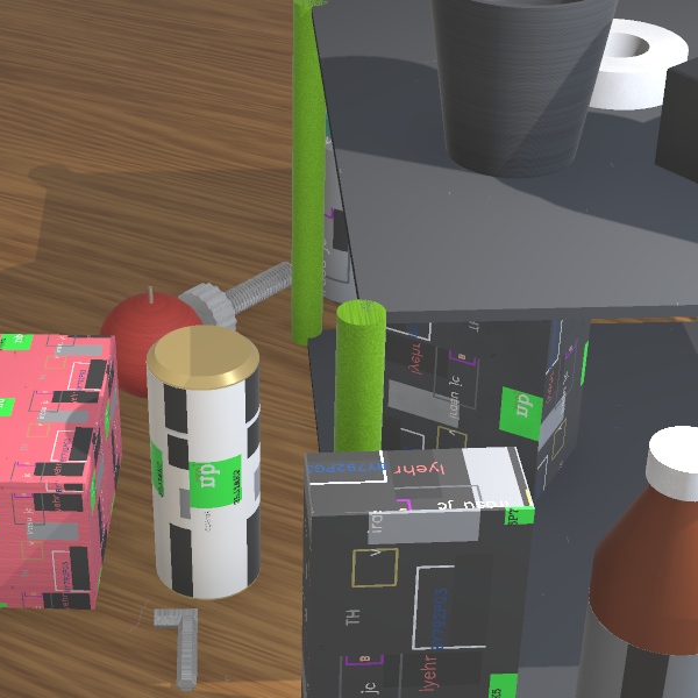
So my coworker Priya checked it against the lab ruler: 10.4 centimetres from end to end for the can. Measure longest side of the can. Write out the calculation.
Actual span = 10.4 cm (from the question)
Answer: 10.4 cm
